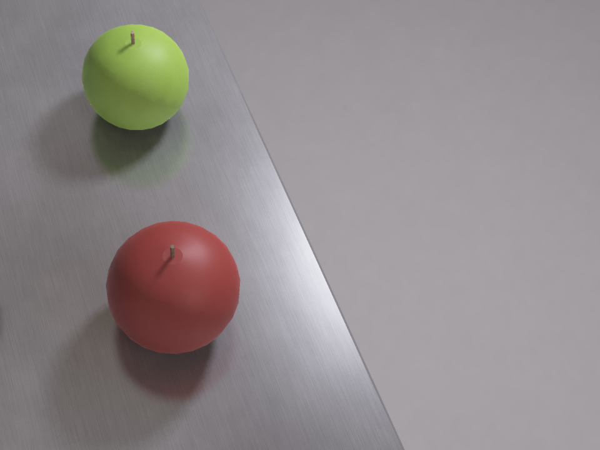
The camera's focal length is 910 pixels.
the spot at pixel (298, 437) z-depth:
54.1 cm
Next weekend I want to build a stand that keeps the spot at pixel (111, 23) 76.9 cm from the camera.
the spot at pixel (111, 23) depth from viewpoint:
70.5 cm
